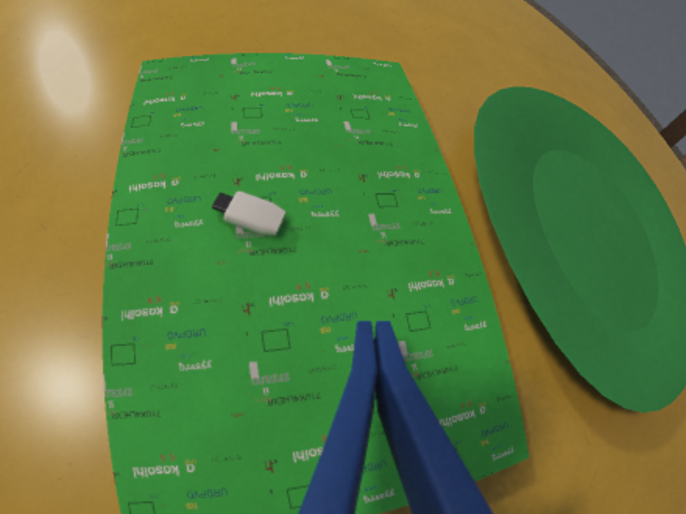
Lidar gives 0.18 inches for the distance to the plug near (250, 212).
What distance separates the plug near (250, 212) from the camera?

That 0.18 inches doesn't fit this picture. I'd estimate 5.4 inches.

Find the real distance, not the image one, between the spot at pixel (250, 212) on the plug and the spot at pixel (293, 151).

1.7 inches

